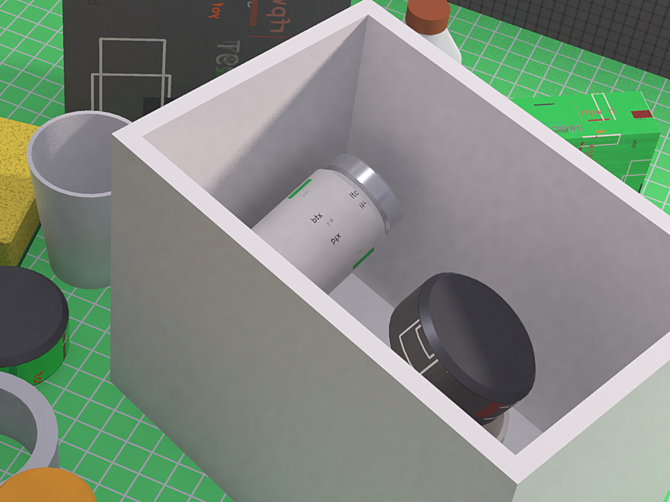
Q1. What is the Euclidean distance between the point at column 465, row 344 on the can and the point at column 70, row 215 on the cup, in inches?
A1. In the real scene, the point at column 465, row 344 on the can and the point at column 70, row 215 on the cup are separated by 11.5 in, point to point.

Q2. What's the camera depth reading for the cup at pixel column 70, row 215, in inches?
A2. The cup at pixel column 70, row 215 has a depth from the camera of 40.1 in.

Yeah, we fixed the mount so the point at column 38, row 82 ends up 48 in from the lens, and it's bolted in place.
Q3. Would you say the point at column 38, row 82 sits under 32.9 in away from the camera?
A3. no

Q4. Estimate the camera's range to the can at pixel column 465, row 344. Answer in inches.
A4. The z-distance from the camera to the can at pixel column 465, row 344 is 34.3 in.

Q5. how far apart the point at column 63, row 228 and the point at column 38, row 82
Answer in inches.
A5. Straight-line distance, the point at column 63, row 228 to the point at column 38, row 82: 8.8 in.

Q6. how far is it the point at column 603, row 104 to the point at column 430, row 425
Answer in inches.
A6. Going straight from the point at column 603, row 104 to the point at column 430, row 425 covers 12.2 in.

